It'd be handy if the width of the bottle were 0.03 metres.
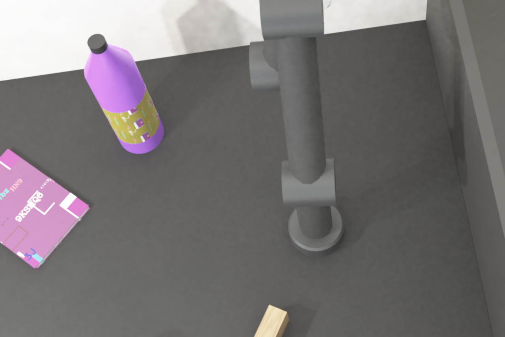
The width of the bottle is 0.08 metres.
